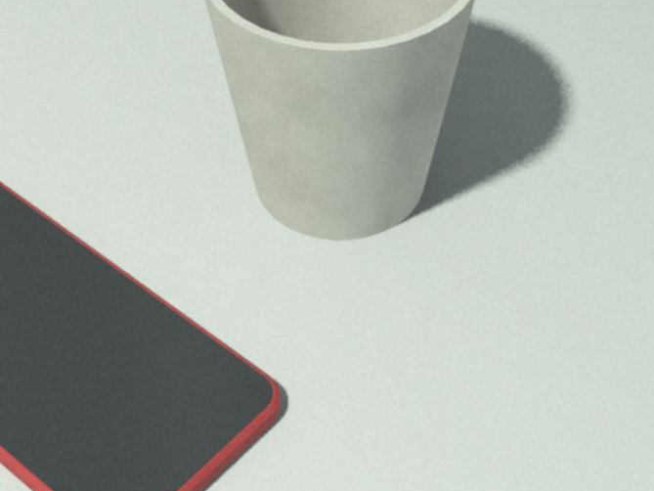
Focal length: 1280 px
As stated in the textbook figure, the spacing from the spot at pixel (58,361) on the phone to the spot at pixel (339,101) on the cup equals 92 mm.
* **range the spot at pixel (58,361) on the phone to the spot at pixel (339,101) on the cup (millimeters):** 92
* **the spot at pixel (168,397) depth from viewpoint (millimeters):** 302
